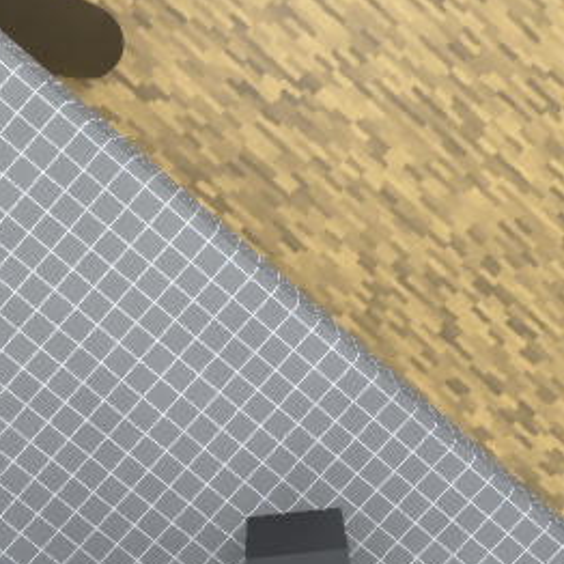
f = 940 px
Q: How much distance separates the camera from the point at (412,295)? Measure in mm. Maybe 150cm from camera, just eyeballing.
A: 1219
